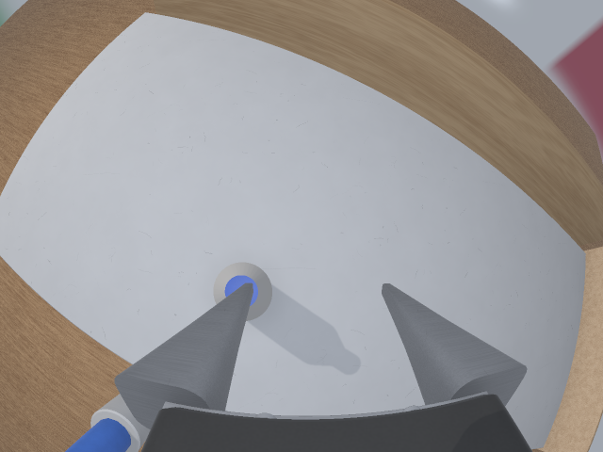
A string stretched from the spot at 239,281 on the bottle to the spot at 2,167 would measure 227.5 cm.
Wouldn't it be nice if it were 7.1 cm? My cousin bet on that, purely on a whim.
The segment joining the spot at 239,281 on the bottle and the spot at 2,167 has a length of 227.5 cm.
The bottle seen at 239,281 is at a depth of 24 cm.
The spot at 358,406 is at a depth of 36.9 cm.
